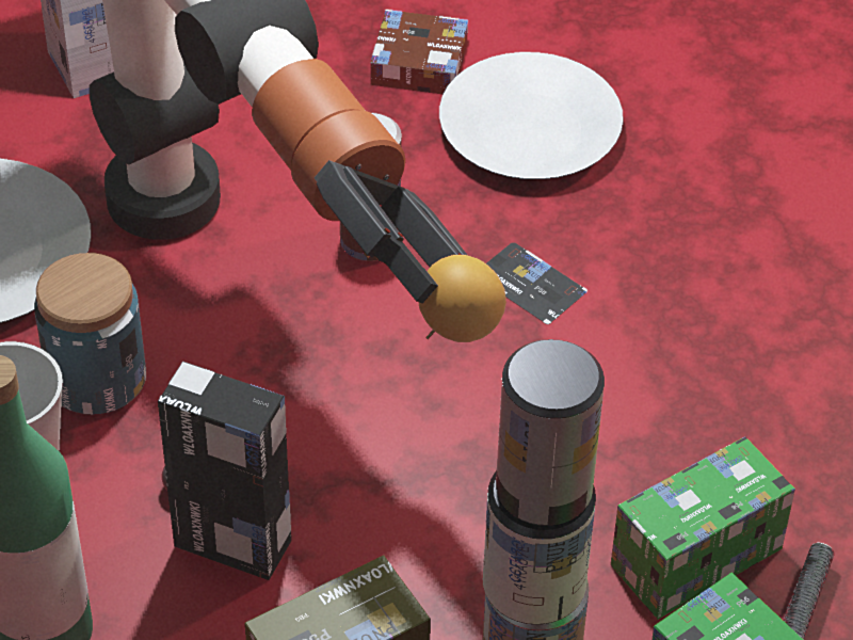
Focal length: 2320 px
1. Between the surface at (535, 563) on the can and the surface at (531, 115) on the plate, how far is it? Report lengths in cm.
approx. 66 cm
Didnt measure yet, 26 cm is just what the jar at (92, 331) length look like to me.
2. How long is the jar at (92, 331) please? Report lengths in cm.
approx. 13 cm
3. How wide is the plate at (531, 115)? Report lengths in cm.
approx. 17 cm
